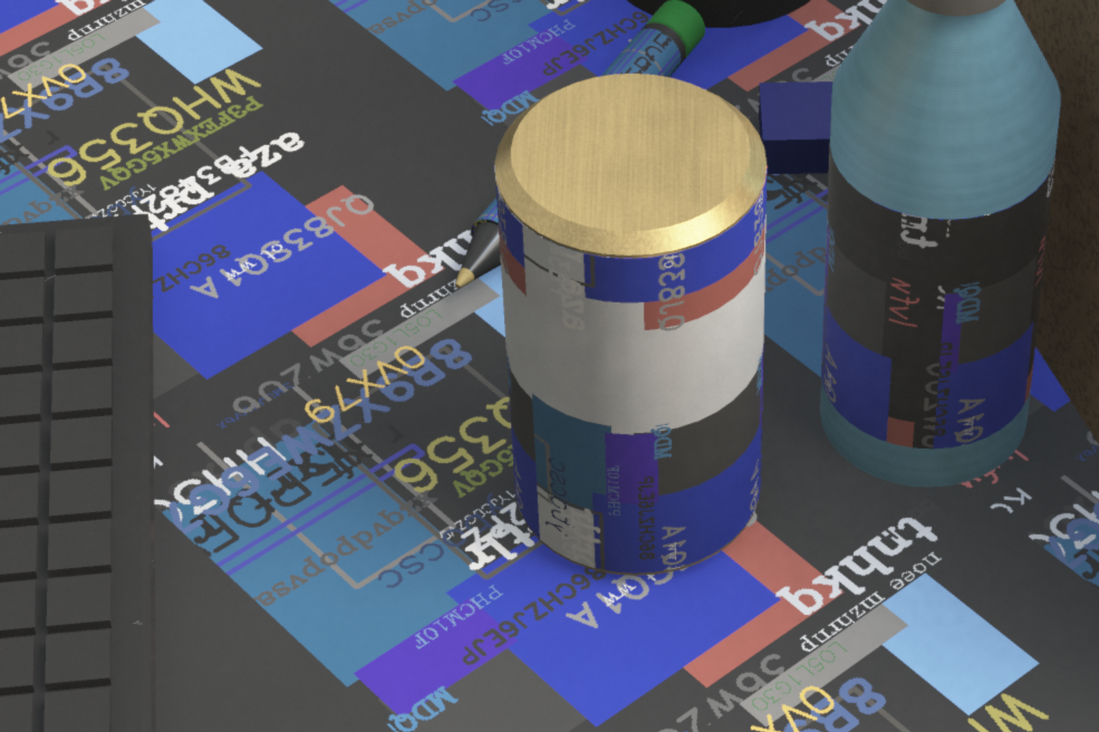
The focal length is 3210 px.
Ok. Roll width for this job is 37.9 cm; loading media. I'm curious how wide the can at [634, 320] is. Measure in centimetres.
6.5
